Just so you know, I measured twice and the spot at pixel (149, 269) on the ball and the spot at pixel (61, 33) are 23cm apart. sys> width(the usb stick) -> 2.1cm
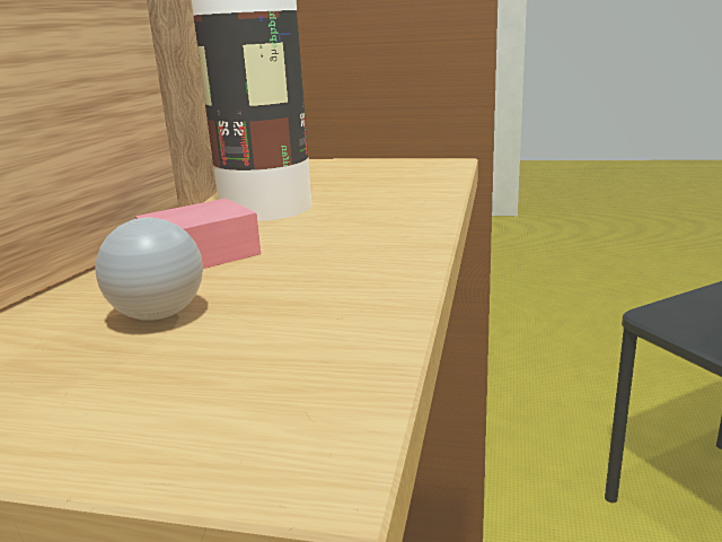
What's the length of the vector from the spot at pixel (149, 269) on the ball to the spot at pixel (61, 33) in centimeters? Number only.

23

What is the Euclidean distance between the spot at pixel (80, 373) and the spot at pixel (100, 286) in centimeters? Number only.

6.7

